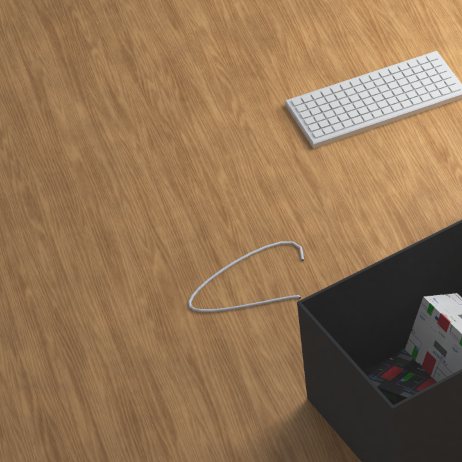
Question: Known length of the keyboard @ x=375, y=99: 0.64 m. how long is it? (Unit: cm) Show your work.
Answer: Physical size ≈ 64.0 cm, as given
There's nothing to calculate: the length is 64.0 cm.
